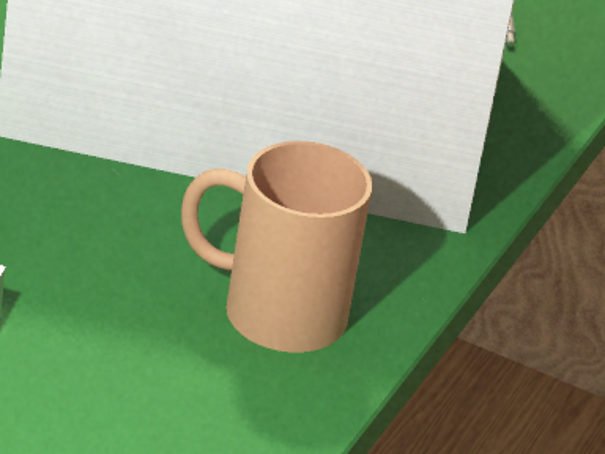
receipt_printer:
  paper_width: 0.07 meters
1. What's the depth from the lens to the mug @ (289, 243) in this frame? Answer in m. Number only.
1.83
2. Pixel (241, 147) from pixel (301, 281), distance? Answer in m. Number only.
0.16
